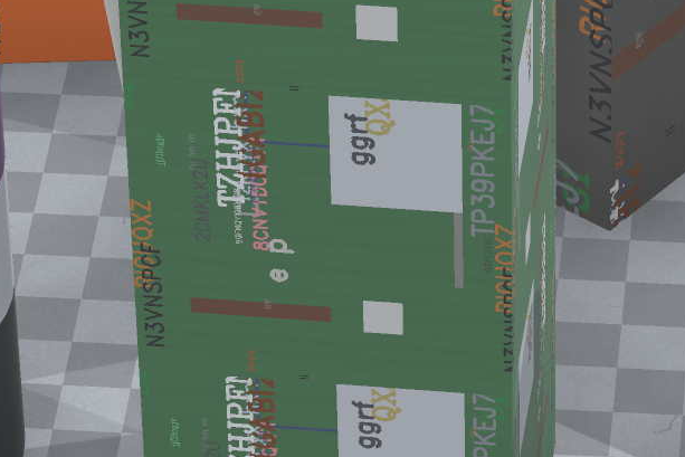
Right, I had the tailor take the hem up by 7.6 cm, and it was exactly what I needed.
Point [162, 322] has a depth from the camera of 102.1 cm.
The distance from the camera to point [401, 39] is 97.5 cm.
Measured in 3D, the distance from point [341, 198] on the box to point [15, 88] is 23.4 cm.
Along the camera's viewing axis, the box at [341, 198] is 99.8 cm out.
